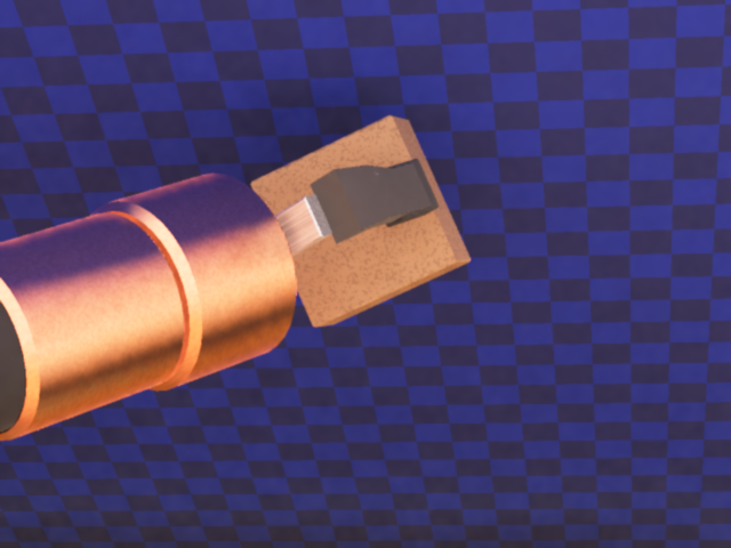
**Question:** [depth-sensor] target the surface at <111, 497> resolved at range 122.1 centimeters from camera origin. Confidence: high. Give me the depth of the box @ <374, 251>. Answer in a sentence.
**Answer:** It's 87.6 centimeters away.

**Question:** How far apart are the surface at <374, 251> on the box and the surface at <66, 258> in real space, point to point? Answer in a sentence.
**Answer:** I get 15.9 centimeters.

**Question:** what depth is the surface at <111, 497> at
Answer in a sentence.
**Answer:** That's 122.1 centimeters.

